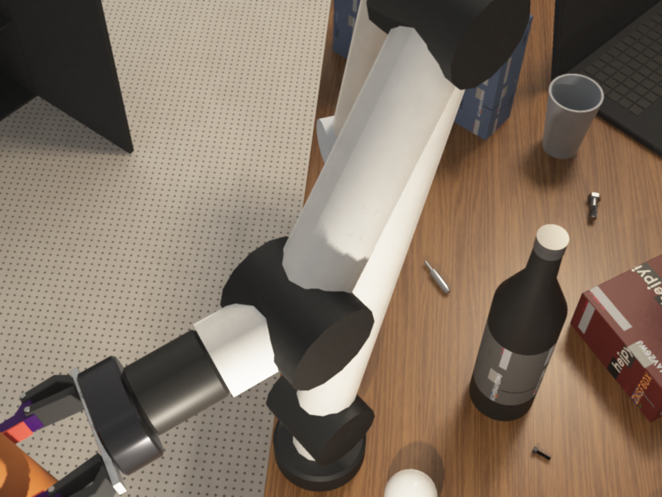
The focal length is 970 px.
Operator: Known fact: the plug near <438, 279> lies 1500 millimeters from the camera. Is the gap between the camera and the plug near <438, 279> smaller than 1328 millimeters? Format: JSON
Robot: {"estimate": false}
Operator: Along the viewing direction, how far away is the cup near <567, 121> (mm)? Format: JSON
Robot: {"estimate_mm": 1583}
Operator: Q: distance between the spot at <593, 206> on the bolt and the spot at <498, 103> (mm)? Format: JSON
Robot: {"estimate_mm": 234}
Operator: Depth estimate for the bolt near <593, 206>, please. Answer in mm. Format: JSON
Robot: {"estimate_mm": 1587}
